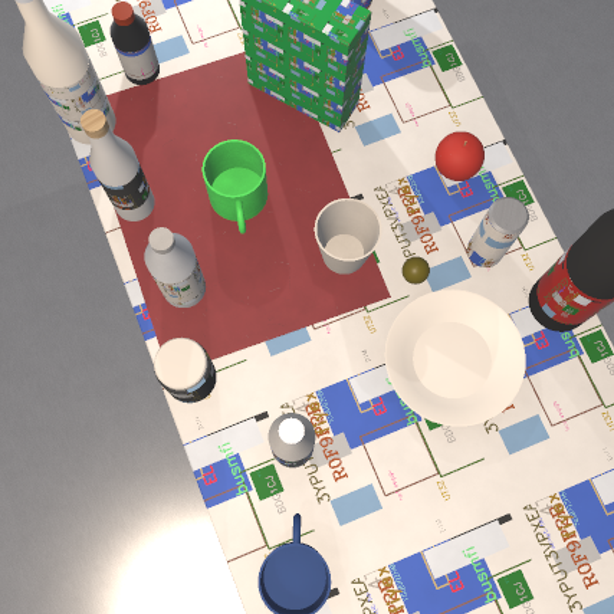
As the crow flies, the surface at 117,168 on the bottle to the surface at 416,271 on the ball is 42.8 centimeters.
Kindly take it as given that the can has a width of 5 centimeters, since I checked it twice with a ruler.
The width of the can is 5 centimeters.
